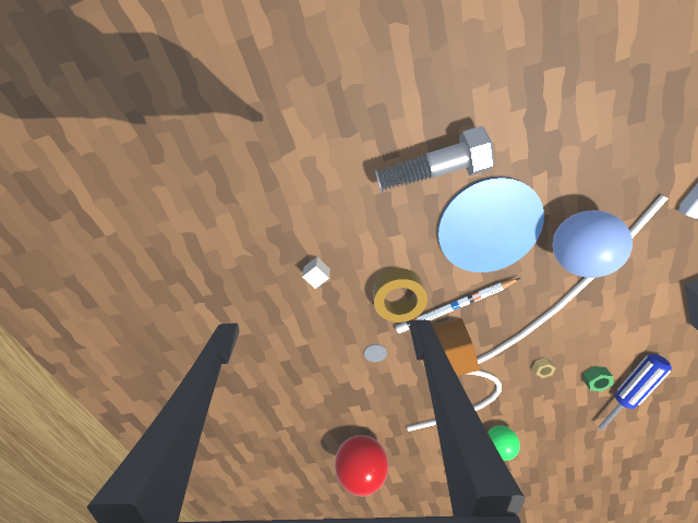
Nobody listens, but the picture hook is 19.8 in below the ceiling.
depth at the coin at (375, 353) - 16.3 in.
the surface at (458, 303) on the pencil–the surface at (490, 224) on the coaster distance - 3.4 in.
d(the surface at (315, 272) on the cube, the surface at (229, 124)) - 5.6 in.
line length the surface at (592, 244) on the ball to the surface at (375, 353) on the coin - 9.1 in.
